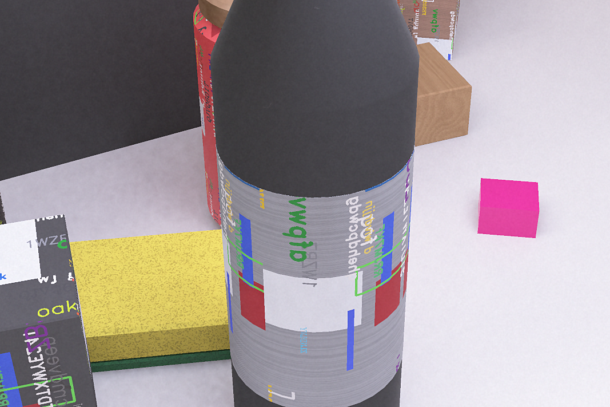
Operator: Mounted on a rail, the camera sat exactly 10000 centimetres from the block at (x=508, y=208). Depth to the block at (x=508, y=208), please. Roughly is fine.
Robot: About 59 centimetres, going by the photo. Is 10000 centimetres a typo?
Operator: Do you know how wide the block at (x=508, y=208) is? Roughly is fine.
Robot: 3 centimetres, roughly.
